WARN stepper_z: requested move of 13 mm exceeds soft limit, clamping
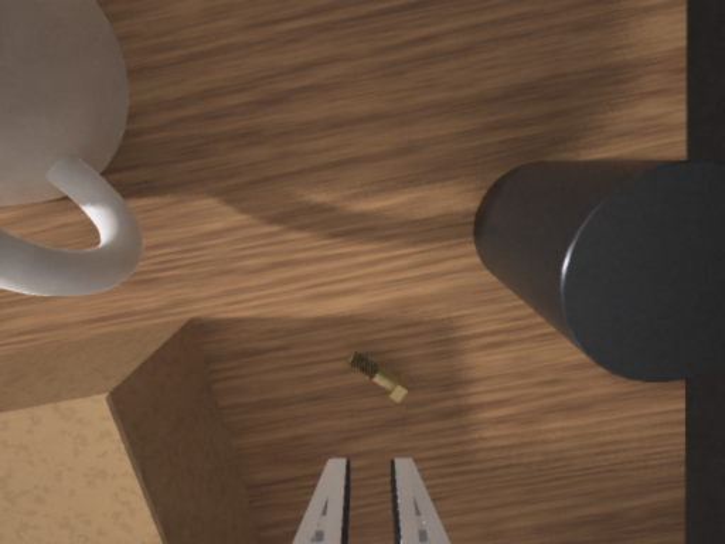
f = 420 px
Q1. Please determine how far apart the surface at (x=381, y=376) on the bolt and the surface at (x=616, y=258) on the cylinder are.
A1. 90 mm

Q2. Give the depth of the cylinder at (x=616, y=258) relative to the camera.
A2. 78 mm

